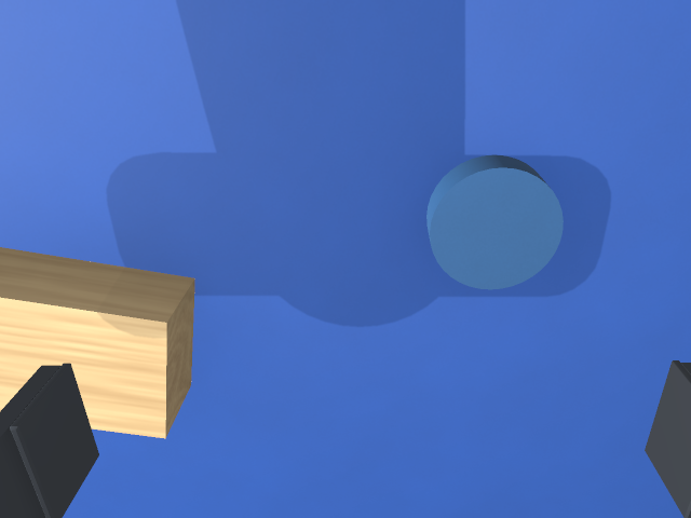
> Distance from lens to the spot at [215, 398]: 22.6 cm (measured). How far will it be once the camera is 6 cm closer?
16.6 cm.
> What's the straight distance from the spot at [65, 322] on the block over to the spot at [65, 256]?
3.3 cm.
